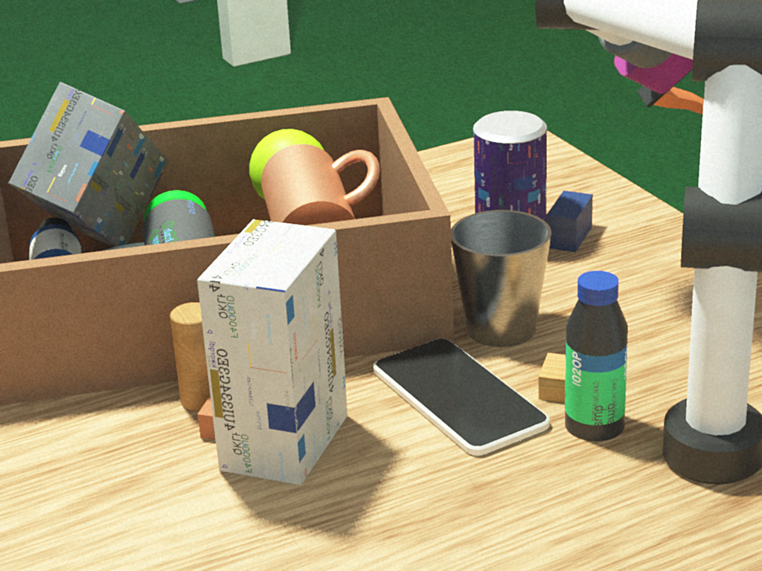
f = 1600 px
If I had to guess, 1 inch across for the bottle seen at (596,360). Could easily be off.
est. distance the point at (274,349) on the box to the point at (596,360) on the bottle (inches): 9.4
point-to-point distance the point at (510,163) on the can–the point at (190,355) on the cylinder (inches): 14.1
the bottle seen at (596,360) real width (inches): 1.8
